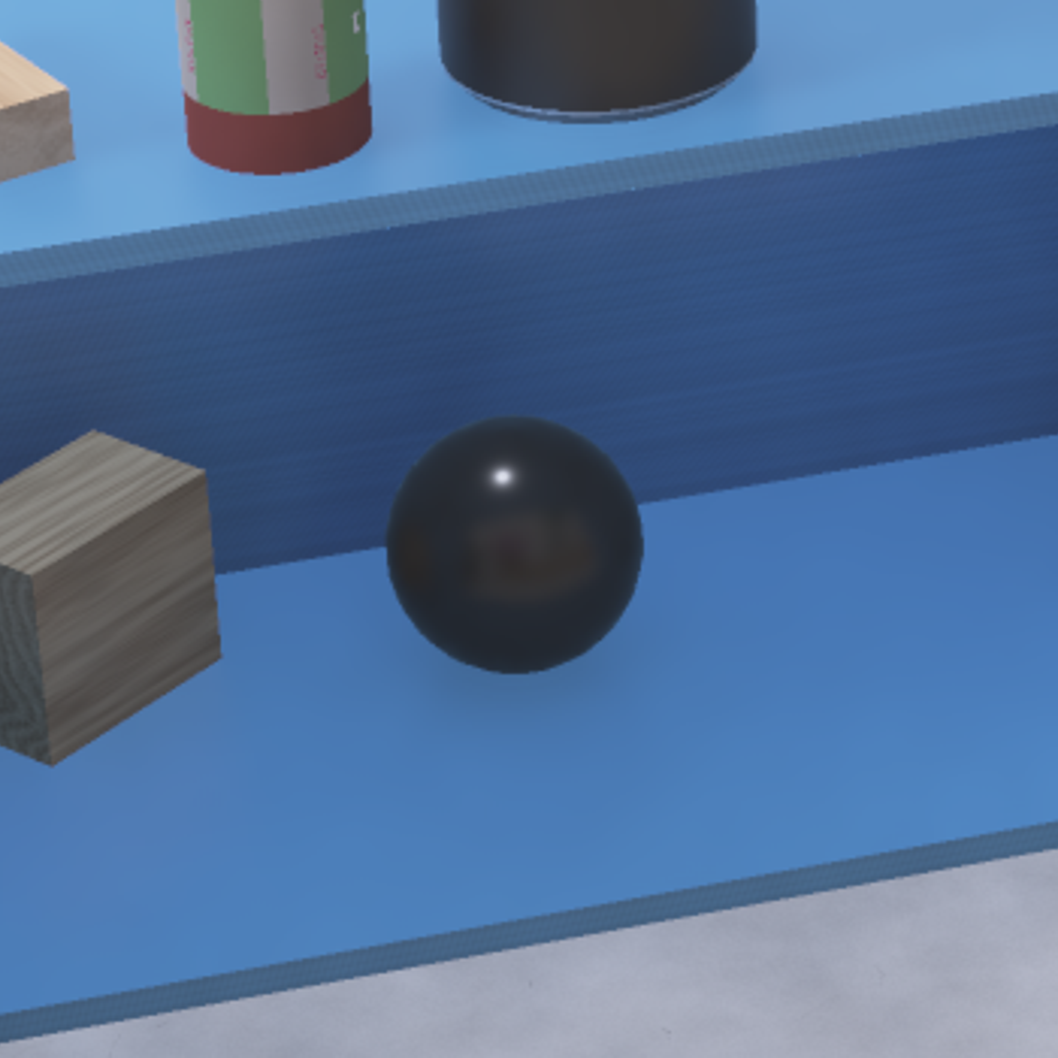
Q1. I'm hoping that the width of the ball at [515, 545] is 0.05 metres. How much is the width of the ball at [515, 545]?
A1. Roughly 0.06 metres

